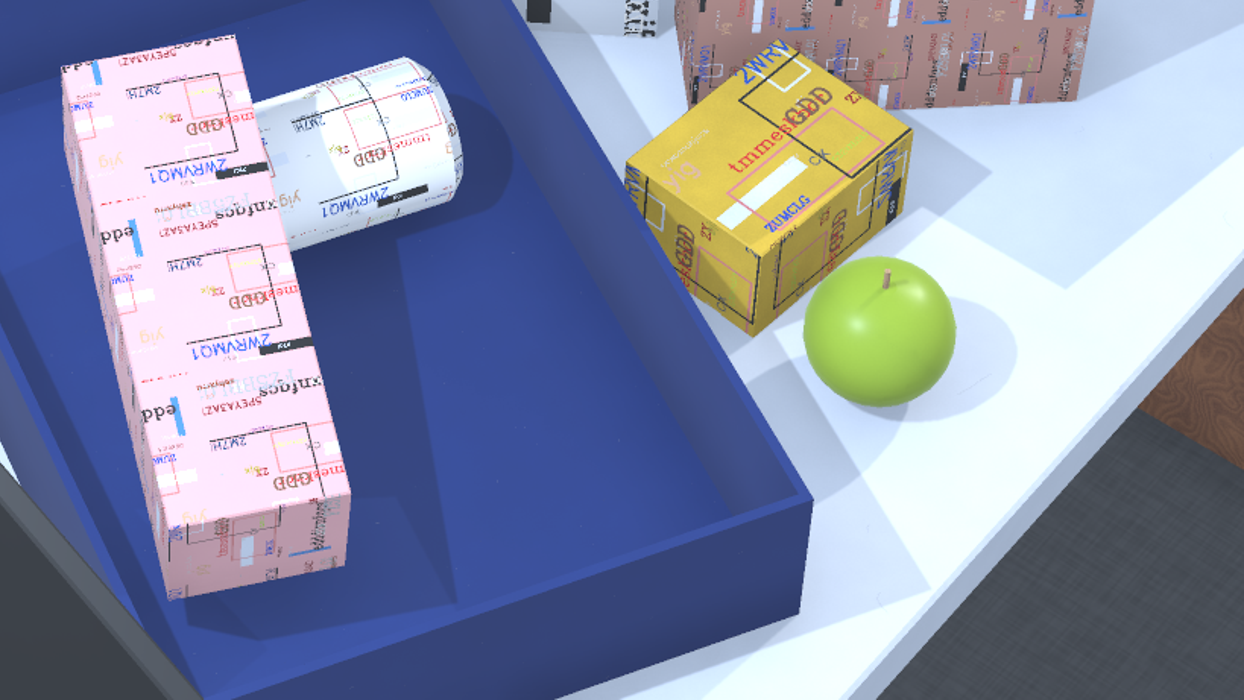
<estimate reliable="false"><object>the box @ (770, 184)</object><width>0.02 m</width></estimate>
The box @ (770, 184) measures 0.11 m across.
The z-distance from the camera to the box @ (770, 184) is 1.84 m.
